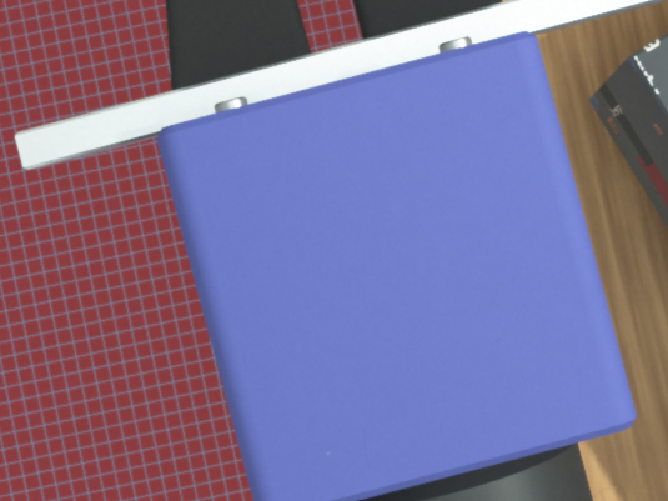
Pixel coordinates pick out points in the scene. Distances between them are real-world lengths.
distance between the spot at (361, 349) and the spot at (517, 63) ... 5cm.
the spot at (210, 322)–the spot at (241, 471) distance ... 117cm.
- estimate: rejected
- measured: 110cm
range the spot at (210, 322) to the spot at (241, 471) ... 110cm.
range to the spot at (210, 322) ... 25cm.
